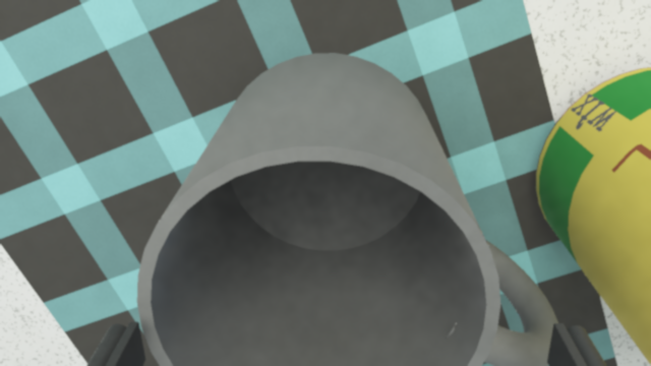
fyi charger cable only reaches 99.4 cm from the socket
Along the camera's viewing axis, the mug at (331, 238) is 21.6 cm out.
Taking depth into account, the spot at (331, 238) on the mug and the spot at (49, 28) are 12.4 cm apart.
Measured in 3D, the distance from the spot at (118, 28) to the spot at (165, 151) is 4.6 cm.
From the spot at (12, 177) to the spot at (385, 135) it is 16.2 cm.
